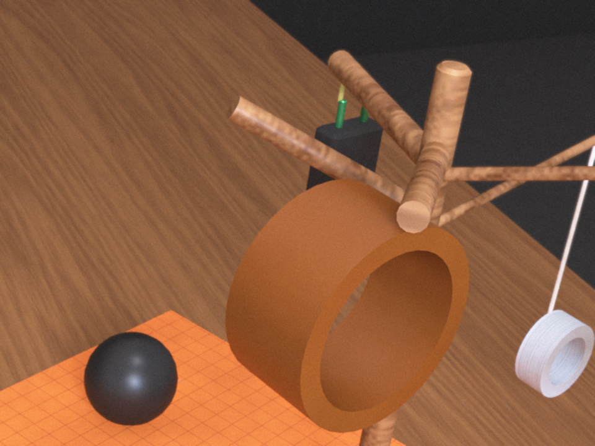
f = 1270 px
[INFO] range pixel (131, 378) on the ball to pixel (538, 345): 23.7 cm
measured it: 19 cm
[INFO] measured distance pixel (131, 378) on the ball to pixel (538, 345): 19 cm
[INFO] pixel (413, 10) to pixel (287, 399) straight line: 255.3 cm
